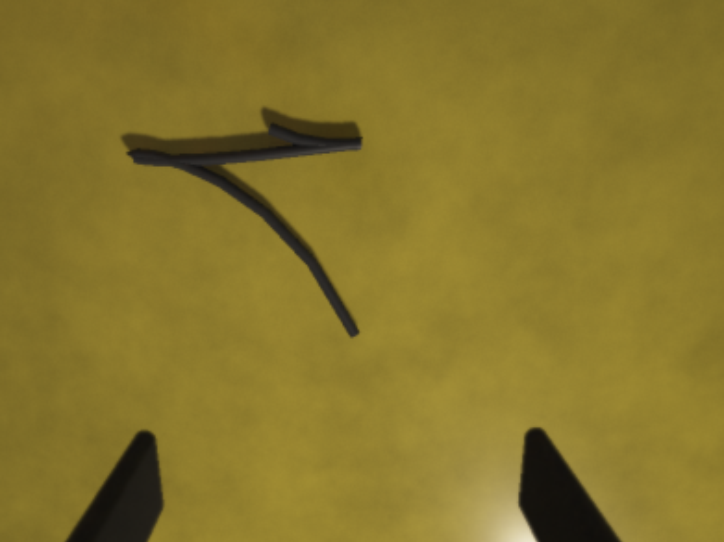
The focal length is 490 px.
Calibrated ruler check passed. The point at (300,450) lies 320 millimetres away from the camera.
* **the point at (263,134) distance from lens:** 263 millimetres
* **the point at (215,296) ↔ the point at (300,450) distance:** 115 millimetres
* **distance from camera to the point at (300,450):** 320 millimetres
